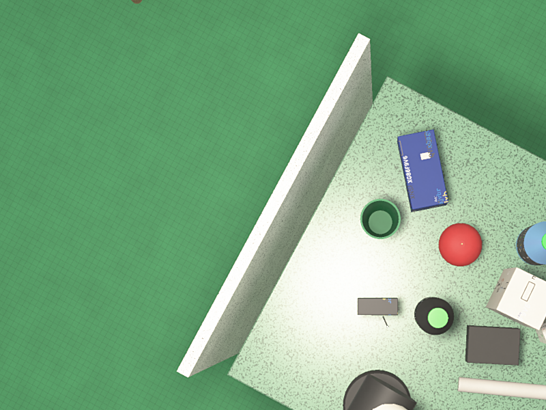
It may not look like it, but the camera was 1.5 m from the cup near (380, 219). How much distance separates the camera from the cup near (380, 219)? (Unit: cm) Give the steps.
Depth = 150.0 cm, as given
Answer: 150.0 cm
